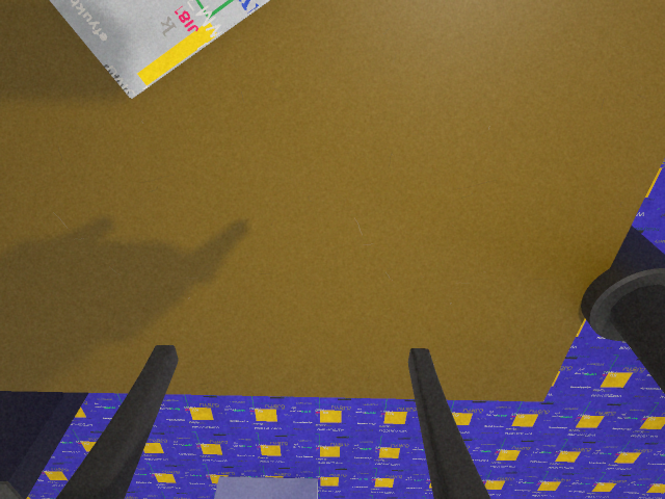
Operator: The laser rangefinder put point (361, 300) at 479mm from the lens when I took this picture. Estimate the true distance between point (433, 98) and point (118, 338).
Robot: Around 466mm
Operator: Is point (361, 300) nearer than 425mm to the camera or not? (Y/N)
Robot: N
